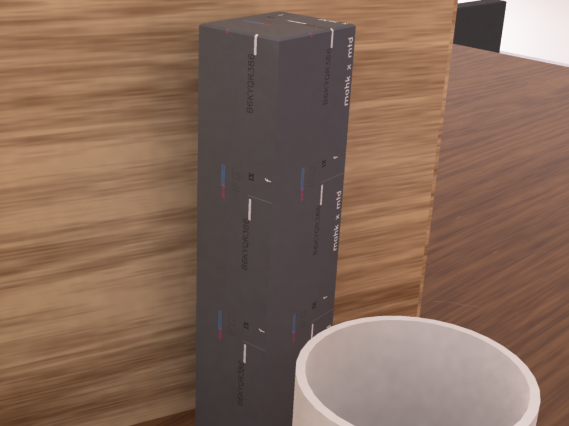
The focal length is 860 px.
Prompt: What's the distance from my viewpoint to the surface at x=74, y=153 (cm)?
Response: About 33.8 centimetres

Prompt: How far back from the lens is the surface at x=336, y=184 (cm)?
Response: About 34.8 centimetres

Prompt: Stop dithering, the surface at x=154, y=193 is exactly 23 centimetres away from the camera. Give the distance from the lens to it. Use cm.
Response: 23 centimetres

